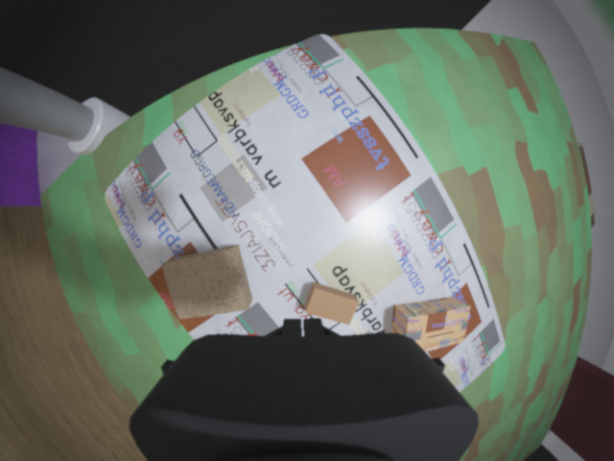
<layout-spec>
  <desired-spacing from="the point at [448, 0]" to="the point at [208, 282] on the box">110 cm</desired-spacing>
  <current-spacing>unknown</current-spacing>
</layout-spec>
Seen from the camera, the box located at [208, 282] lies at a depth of 24 cm.
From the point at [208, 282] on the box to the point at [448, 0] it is 82 cm.
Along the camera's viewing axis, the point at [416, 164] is 28 cm out.
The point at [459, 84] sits 27 cm from the camera.
